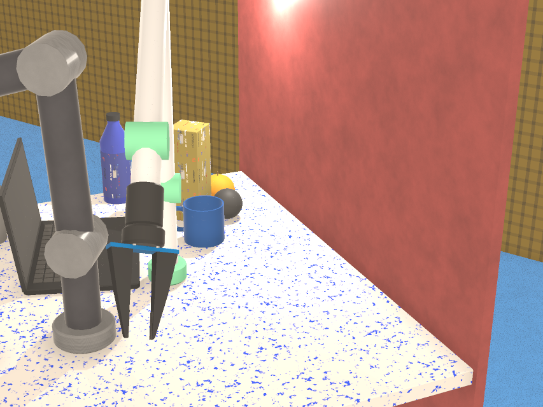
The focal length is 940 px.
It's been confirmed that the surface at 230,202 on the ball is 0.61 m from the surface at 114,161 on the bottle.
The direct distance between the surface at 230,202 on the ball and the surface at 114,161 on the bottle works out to 0.61 m.
